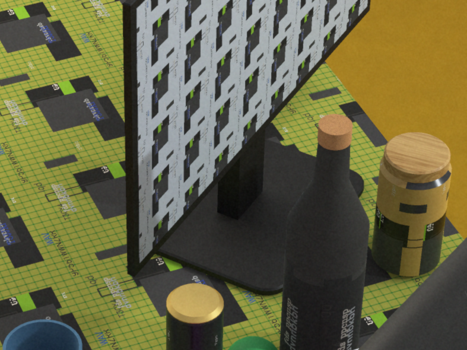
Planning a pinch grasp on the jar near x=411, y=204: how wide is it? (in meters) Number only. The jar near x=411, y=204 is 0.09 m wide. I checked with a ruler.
0.09
